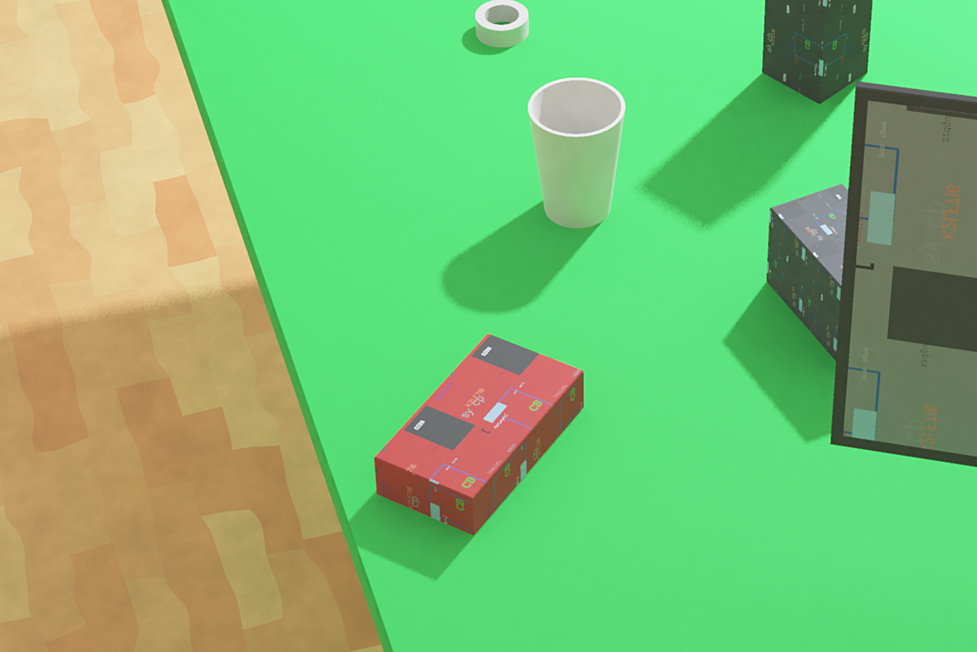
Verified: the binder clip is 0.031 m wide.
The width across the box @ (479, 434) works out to 0.1 m.
